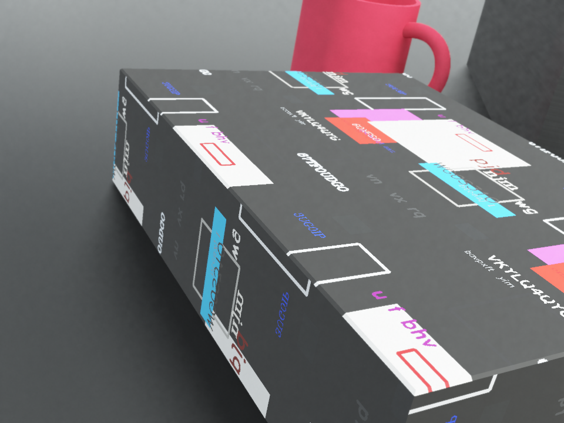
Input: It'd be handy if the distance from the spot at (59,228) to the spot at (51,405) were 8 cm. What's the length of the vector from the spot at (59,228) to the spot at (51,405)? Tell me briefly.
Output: ~10.4 cm
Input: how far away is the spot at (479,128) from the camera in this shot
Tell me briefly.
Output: Depth: 32.4 cm.
